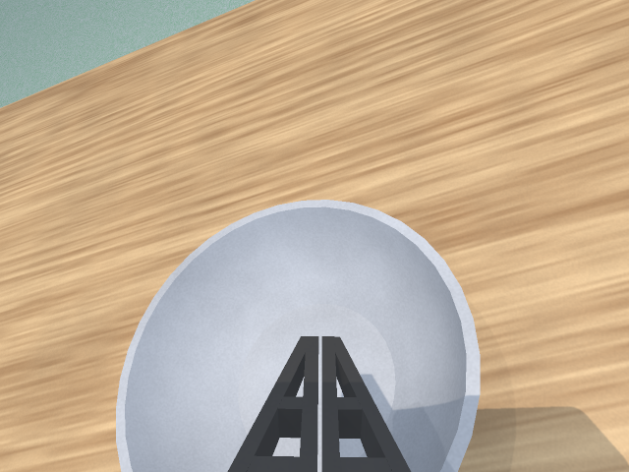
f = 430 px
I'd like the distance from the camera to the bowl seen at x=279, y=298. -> approx. 15.6 cm
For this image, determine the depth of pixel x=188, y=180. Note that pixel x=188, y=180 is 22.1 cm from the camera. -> 22.1 cm
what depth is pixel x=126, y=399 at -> approx. 12.4 cm
